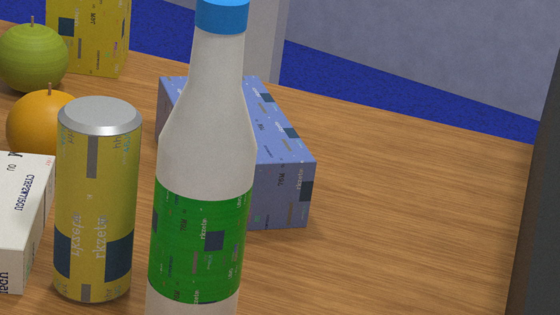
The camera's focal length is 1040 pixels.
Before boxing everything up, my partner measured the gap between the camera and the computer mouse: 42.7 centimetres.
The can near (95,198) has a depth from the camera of 65.7 centimetres.
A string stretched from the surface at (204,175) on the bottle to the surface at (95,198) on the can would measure 9.1 centimetres.
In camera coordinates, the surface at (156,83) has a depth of 103 centimetres.
